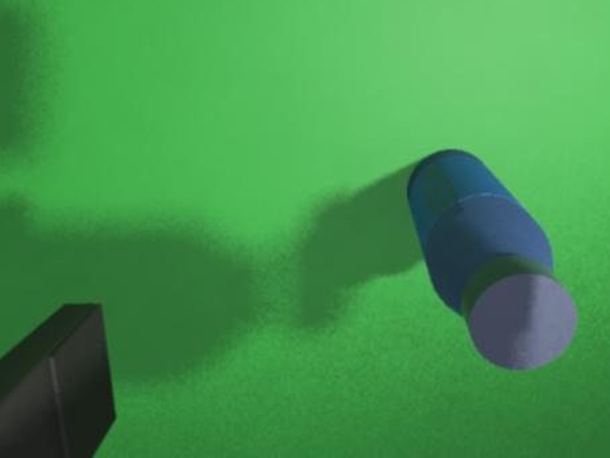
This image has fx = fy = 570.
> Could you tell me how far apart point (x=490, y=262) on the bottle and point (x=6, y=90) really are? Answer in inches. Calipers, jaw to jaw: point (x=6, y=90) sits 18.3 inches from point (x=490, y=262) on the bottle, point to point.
18.3 inches.
